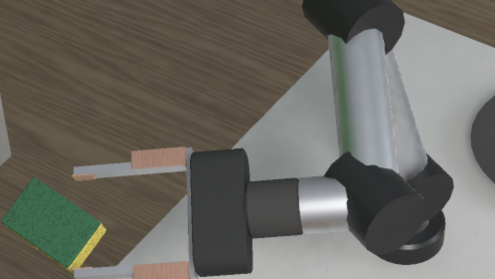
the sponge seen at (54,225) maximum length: 0.09 m
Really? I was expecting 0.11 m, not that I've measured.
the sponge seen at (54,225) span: 0.09 m
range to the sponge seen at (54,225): 1.57 m
